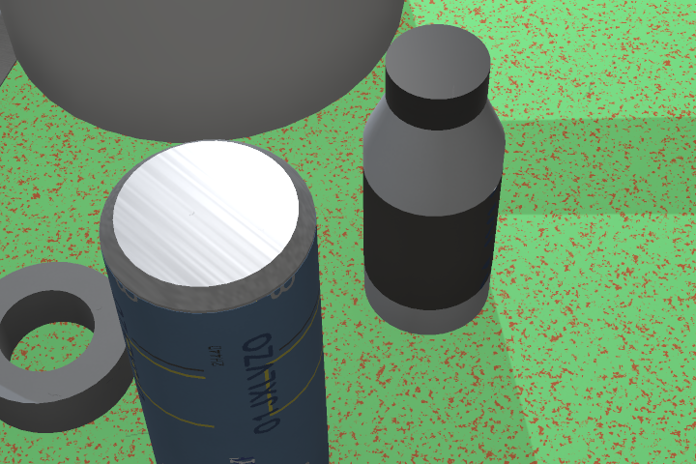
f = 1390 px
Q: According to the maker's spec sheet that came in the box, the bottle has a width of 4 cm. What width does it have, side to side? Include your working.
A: Real size = 4.0 cm (your figure)
No estimate is needed, so the answer is 4.0 cm.
